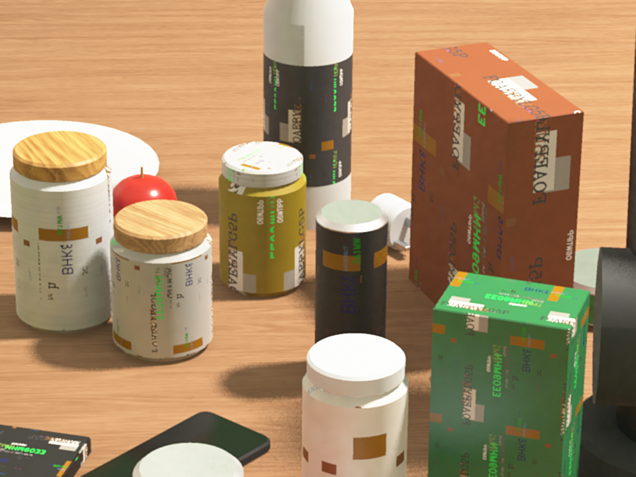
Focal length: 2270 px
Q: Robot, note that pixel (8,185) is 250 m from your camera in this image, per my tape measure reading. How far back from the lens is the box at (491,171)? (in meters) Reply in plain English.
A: I'd say 1.68 m.
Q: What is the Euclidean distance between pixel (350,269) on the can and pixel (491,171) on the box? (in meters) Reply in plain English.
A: Roughly 0.13 m in a straight line.
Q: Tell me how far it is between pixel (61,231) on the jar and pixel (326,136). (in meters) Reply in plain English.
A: Estimated: 0.29 m.
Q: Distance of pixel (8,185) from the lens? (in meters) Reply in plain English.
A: About 2.02 m, going by the photo. Is 250 m a typo?
